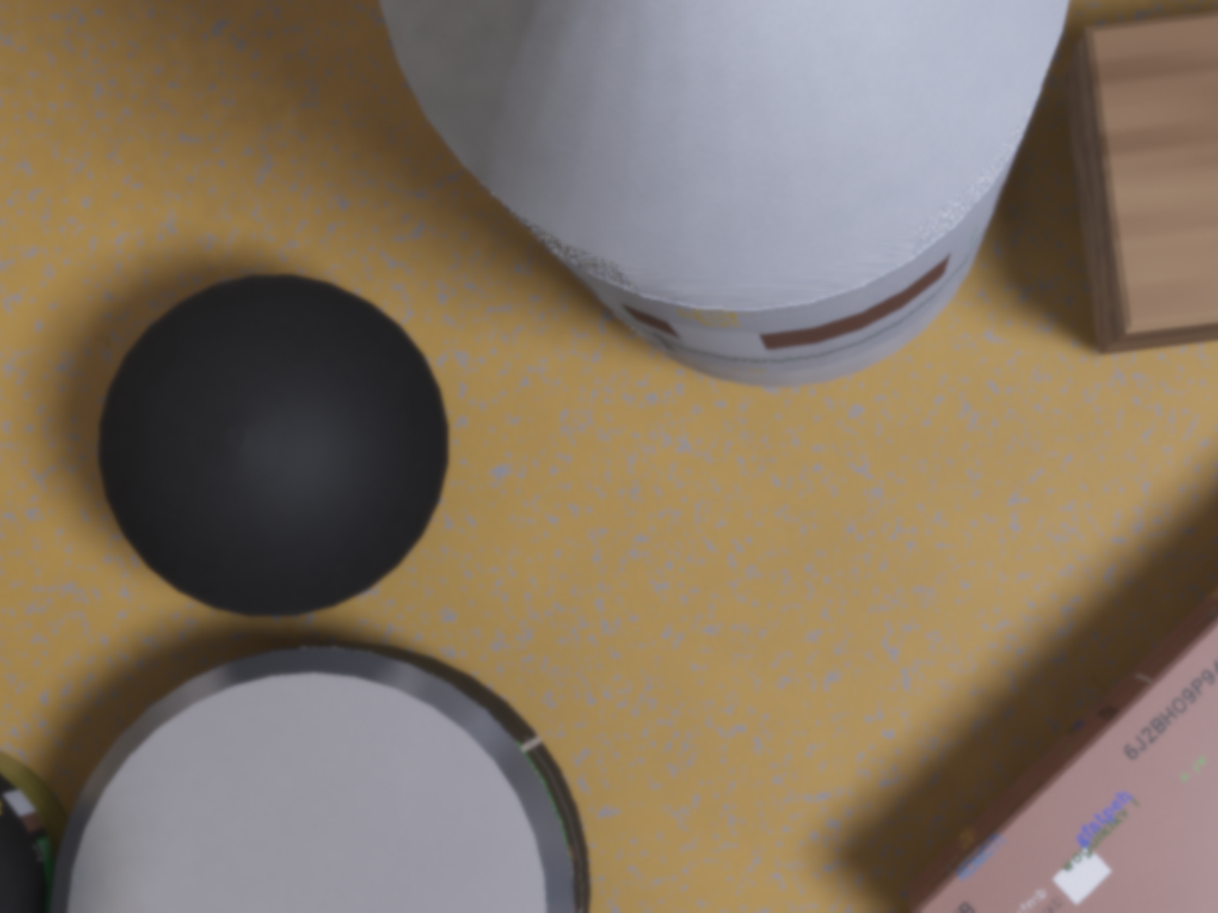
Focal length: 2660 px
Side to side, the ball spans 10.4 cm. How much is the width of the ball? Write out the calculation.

True span ≈ 10.4 cm, as given
No estimate is needed, so the answer is 10.4 cm.
